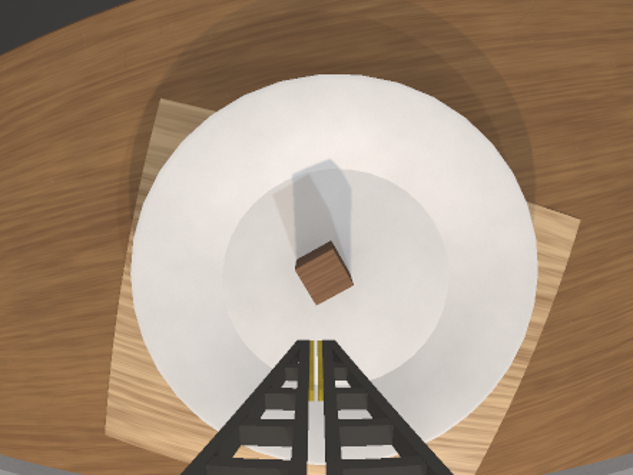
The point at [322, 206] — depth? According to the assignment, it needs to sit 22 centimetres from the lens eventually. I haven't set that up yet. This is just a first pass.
23.9 centimetres
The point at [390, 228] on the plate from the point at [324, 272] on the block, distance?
4.5 centimetres
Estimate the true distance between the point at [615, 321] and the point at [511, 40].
19.5 centimetres
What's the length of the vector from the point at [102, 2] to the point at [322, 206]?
87.7 centimetres
